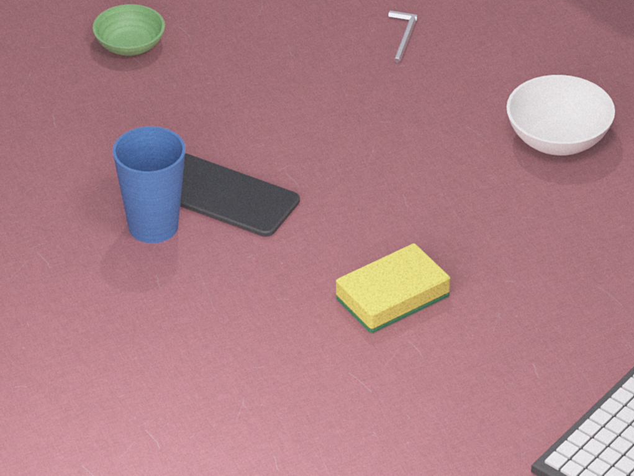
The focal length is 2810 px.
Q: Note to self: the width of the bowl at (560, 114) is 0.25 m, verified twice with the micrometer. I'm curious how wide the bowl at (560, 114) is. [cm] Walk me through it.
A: True size = 25.0 cm (as stated)
So the width is 25.0 cm.
